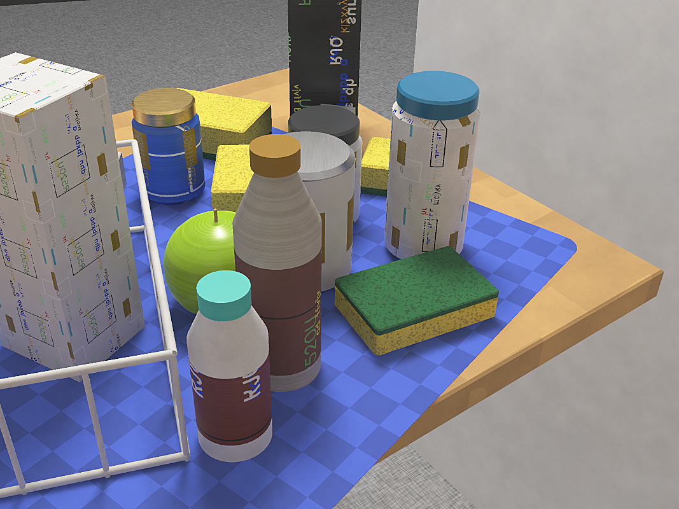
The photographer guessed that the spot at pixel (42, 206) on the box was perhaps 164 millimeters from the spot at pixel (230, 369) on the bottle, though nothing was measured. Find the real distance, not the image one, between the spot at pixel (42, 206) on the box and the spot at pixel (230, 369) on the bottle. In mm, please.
Looks like 147 millimeters.
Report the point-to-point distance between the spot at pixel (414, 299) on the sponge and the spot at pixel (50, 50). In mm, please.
About 3041 millimeters apart.
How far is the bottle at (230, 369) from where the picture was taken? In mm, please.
448 millimeters.
